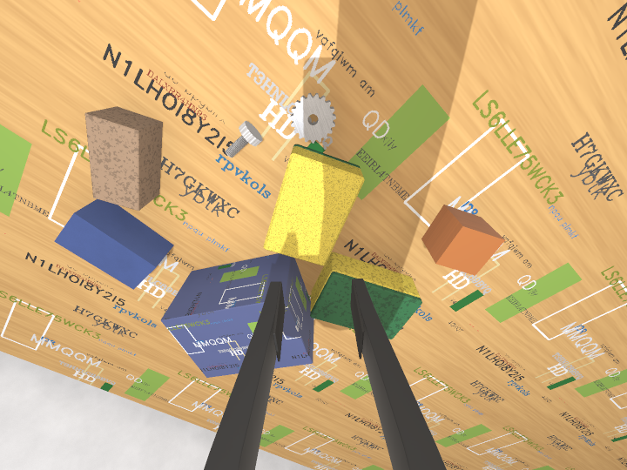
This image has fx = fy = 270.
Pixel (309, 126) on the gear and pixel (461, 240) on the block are 6.1 in apart.
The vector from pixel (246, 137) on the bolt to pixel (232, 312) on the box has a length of 5.8 in.
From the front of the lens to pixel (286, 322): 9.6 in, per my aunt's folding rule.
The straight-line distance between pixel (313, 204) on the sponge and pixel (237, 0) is 5.8 in.
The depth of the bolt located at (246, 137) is 8.3 in.
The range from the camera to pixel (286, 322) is 9.6 in.
